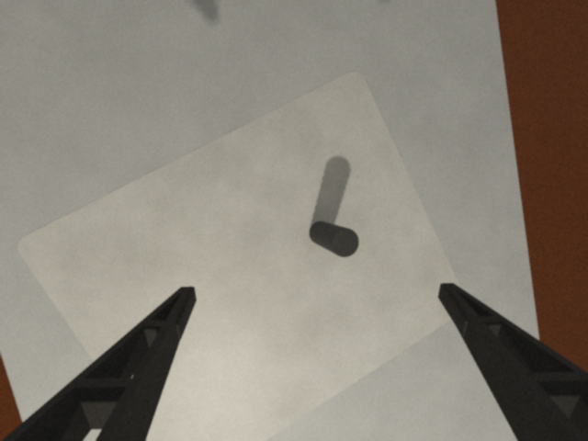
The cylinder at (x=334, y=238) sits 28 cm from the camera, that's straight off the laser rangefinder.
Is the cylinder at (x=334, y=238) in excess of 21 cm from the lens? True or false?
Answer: true
